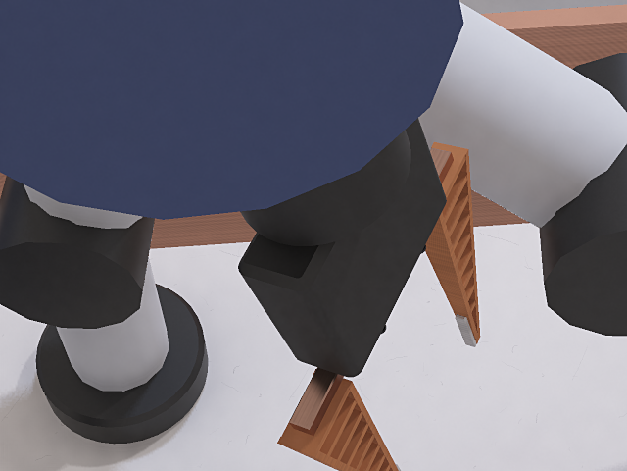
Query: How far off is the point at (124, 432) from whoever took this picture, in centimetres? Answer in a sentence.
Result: The camera is 78.3 cm from the point at (124, 432).
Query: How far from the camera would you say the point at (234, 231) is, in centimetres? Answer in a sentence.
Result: The camera is 108.7 cm from the point at (234, 231).
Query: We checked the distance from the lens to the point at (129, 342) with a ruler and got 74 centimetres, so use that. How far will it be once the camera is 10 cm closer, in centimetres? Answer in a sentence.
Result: Going by the figure you gave, it's 64 cm.
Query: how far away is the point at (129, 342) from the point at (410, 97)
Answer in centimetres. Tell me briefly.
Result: 53.4 cm
